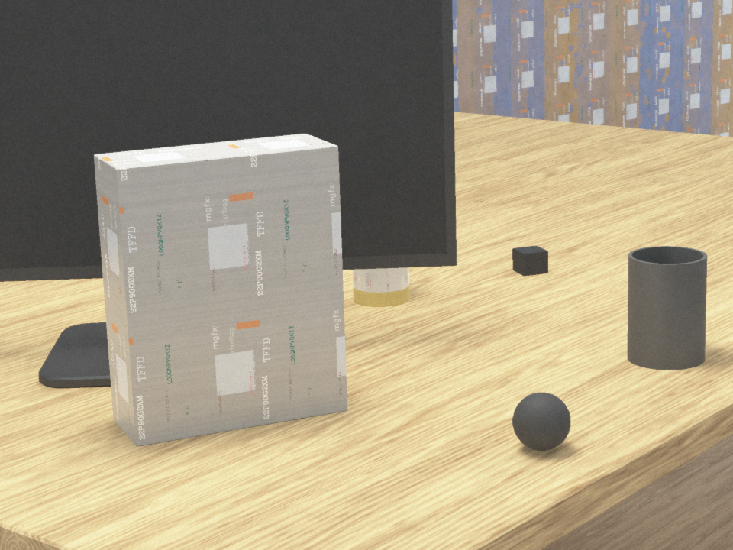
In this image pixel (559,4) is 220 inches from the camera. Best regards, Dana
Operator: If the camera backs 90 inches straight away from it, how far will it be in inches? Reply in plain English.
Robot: It works out to 310 inches.
